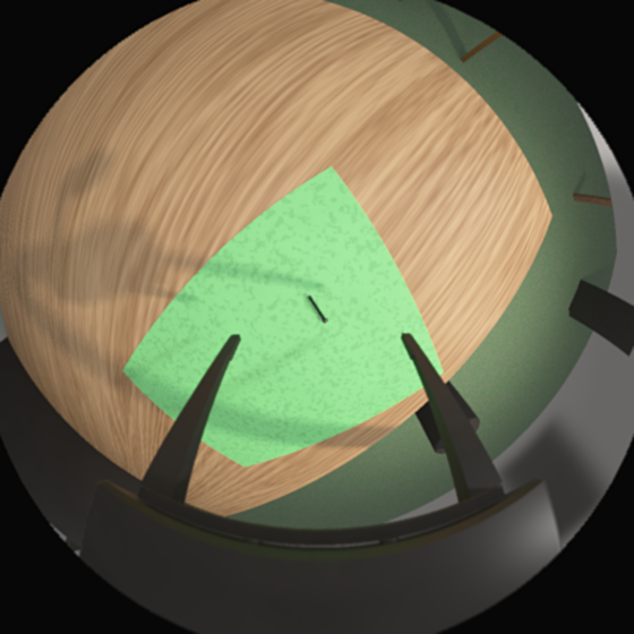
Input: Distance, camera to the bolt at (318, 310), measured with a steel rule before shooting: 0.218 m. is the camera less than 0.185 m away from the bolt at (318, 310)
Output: No.
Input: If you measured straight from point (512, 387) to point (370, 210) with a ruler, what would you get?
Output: I get 3.043 m.
